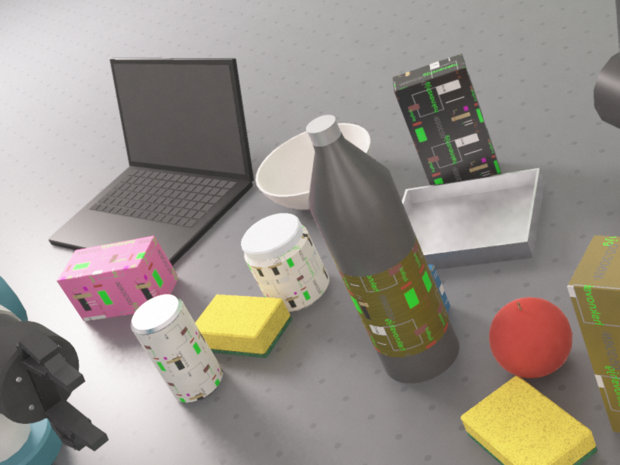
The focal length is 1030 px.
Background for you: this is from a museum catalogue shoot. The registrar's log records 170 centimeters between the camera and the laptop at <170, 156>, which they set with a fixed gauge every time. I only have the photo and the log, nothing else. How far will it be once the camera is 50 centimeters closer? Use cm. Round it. 120 centimeters
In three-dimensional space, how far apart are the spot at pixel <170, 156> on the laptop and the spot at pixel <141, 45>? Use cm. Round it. 68 centimeters
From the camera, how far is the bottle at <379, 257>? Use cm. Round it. 101 centimeters
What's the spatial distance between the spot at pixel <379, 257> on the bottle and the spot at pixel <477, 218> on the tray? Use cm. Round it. 32 centimeters
